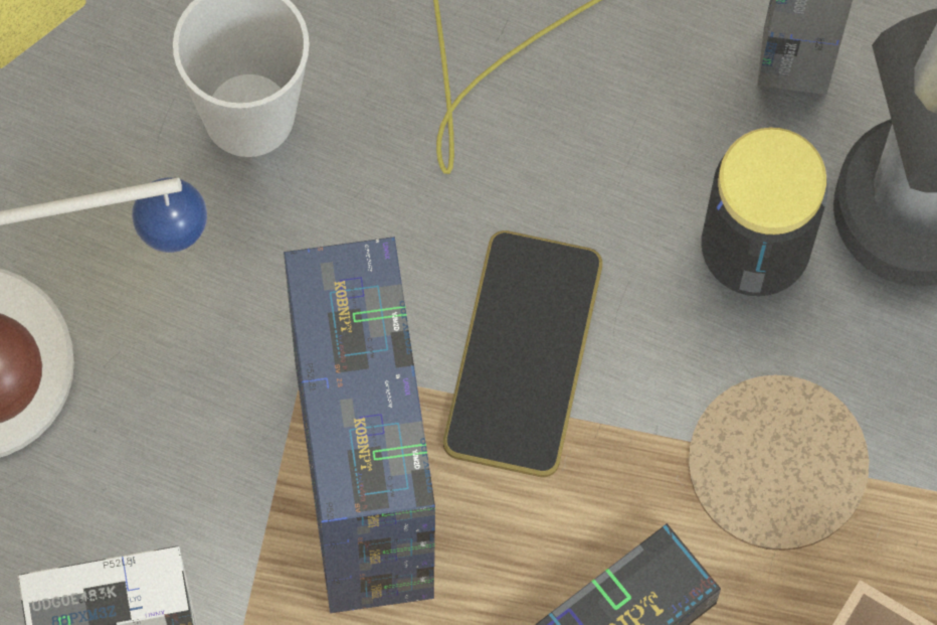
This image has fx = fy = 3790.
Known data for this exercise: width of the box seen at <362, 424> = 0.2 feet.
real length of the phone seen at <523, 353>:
0.5 feet.
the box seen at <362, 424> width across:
0.2 feet.
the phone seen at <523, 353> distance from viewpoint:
7.1 feet.
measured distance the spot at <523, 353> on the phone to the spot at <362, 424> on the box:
0.8 feet.
